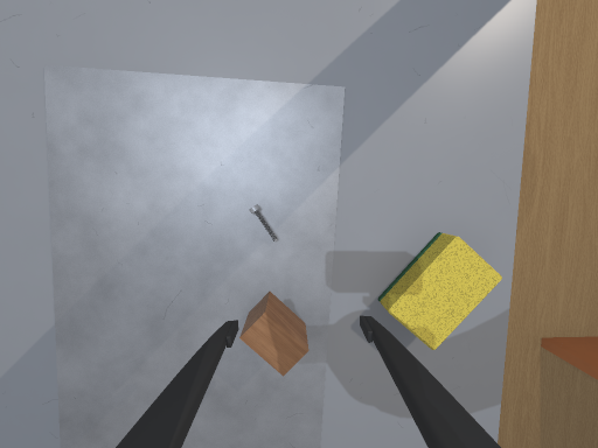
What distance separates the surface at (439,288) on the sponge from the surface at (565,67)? 60.6 inches
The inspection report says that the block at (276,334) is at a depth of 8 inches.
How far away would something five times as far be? 40 inches
